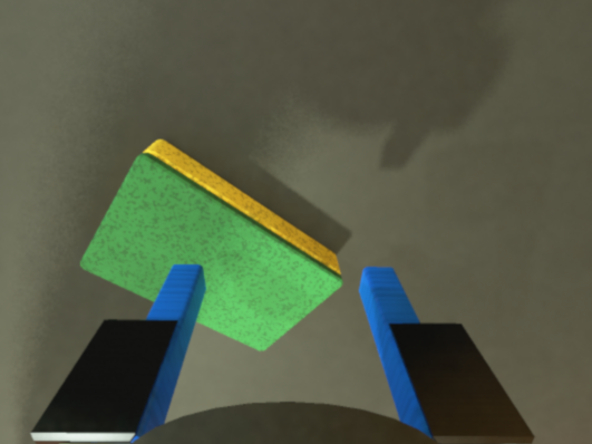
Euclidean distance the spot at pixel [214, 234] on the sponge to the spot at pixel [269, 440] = 104 mm
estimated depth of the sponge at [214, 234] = 135 mm
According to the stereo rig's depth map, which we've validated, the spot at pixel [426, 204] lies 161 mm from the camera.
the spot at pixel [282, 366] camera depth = 230 mm
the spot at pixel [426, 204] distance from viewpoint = 161 mm
